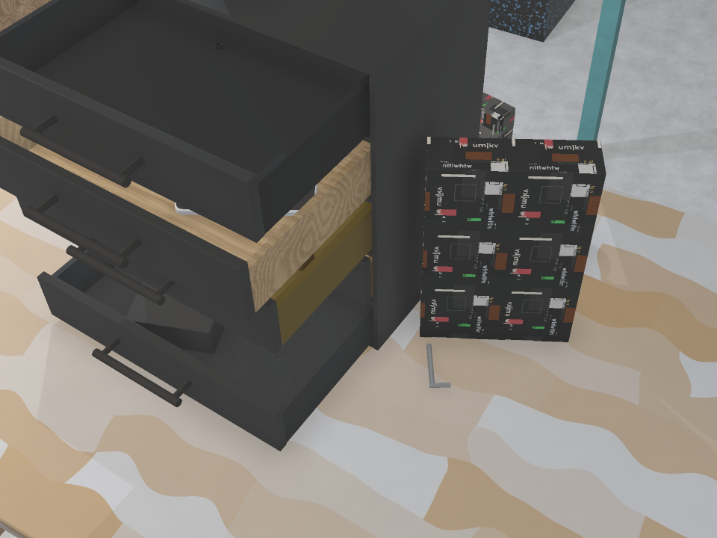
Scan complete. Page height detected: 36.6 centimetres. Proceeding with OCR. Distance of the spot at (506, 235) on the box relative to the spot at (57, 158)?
About 51.6 centimetres.

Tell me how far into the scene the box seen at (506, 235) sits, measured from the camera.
Its depth is about 107.3 centimetres.

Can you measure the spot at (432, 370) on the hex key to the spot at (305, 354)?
Around 16 centimetres.

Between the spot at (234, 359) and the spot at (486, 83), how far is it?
Roughly 214.8 centimetres in a straight line.

